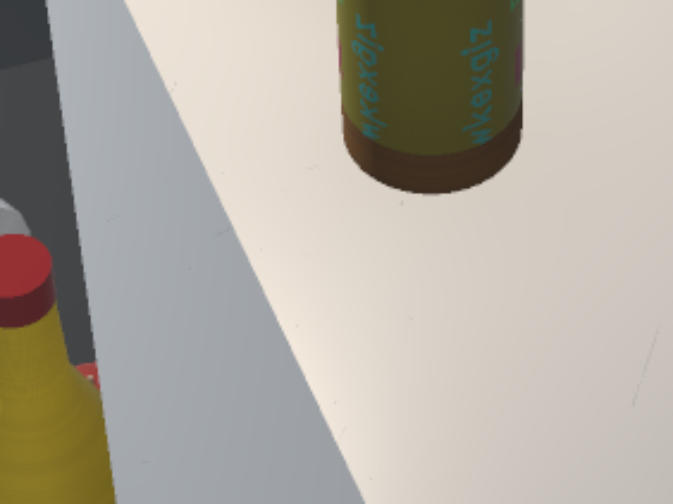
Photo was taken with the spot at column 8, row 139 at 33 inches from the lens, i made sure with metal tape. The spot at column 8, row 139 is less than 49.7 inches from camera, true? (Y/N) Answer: Y
